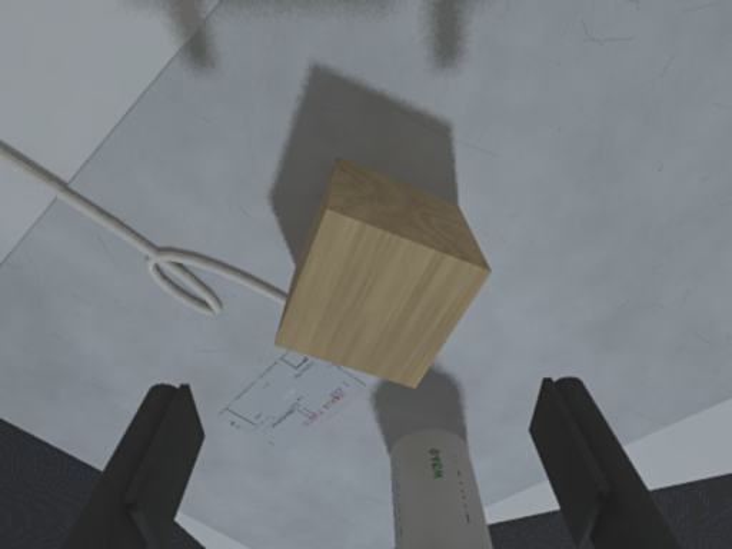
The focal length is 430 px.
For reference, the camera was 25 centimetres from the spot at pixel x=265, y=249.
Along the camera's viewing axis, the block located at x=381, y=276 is 17.6 centimetres out.
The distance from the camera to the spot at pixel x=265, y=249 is 25 centimetres.
